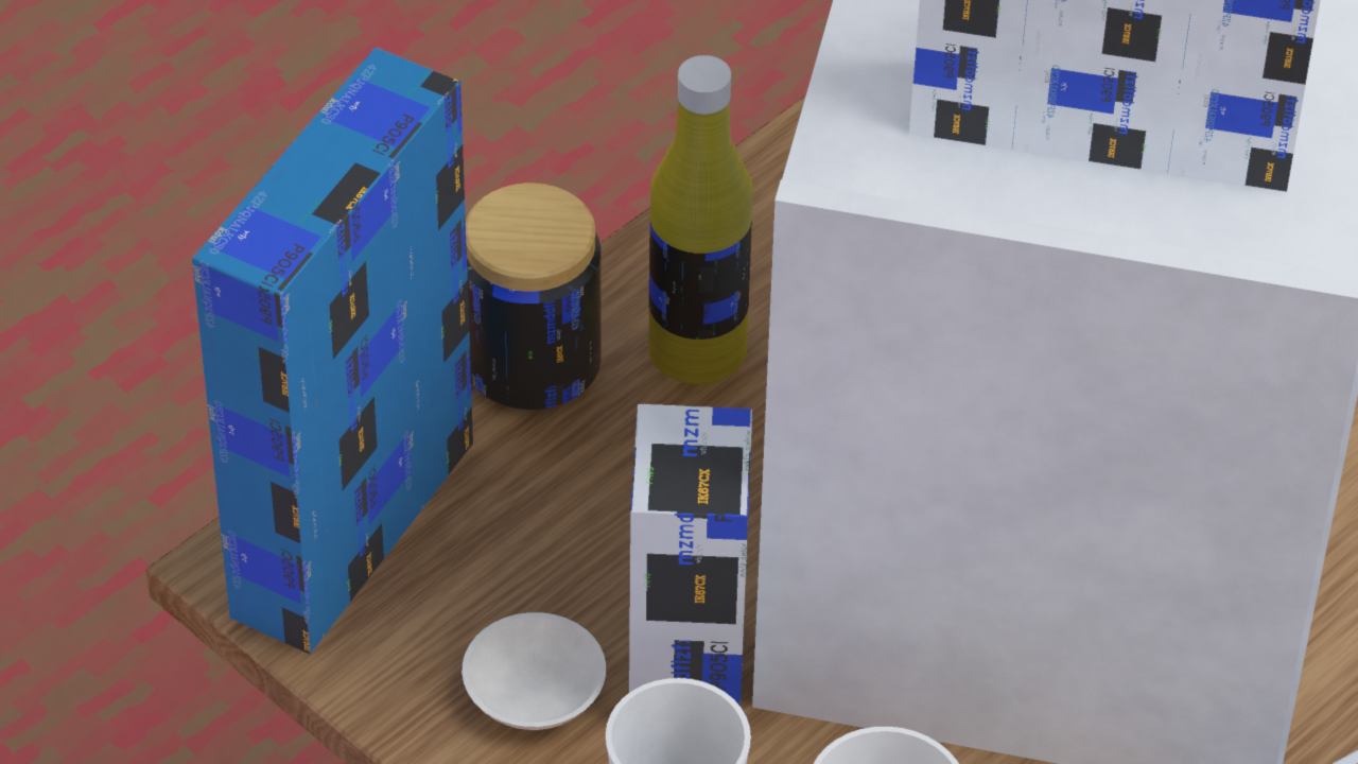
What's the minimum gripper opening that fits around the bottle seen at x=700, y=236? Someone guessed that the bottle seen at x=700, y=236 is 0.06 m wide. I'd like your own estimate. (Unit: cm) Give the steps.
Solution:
Distance ≈ 245.6 cm
Edge pixels: (649, 218), (751, 221)
Size in pixels = √((751 - 649)² + (221 - 218)²) = 102 px
Focal length ≈ 4220 px
Actual size = distance × size in pixels / focal length = 245.6 × 102 / 4220 = 5.9 cm
